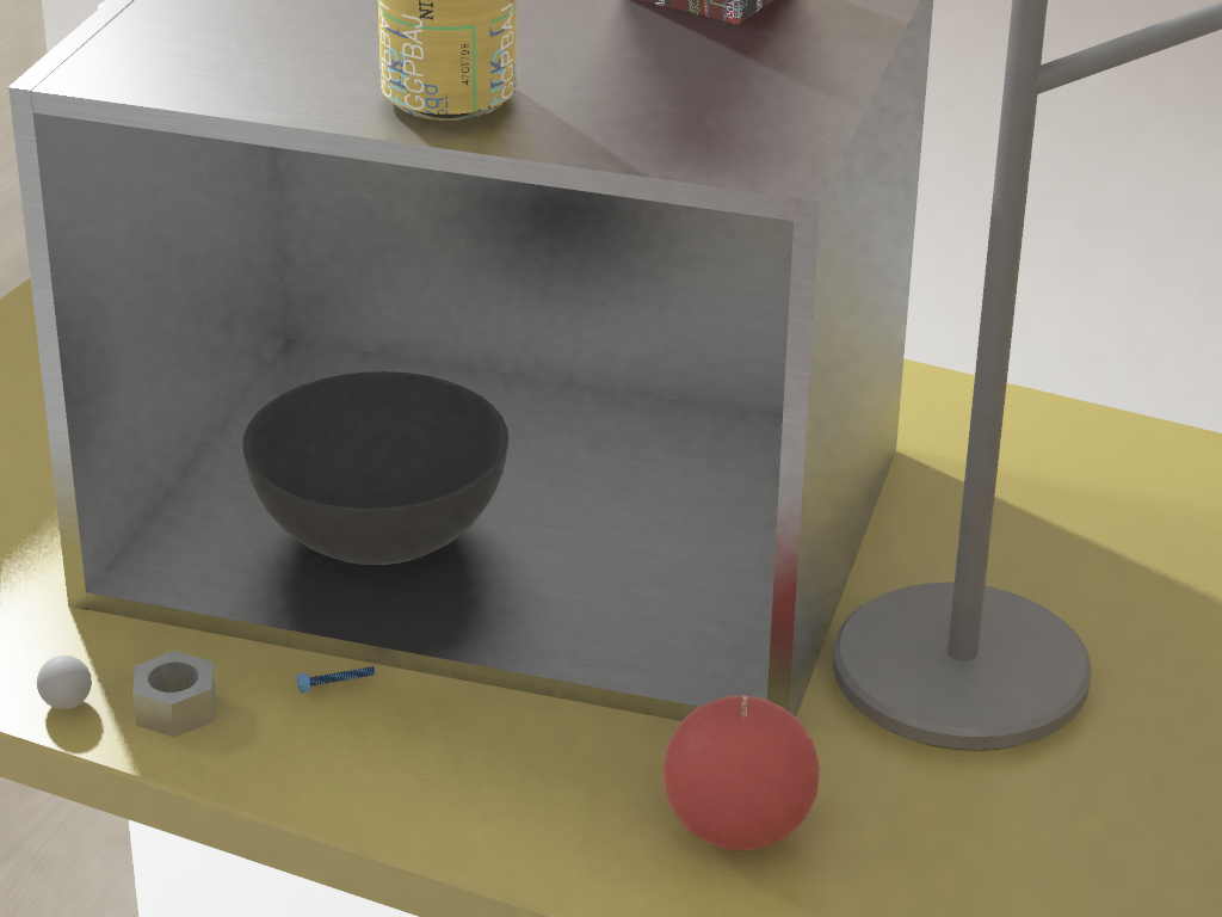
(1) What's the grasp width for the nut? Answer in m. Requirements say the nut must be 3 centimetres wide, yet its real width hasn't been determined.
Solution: 0.04 metres.
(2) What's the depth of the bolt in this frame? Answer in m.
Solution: 1.36 metres.
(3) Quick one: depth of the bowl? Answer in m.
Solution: 1.49 metres.
